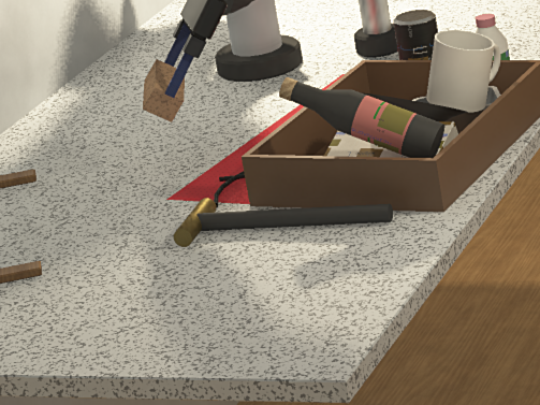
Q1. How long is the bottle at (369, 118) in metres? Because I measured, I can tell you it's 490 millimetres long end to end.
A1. 0.49 m.

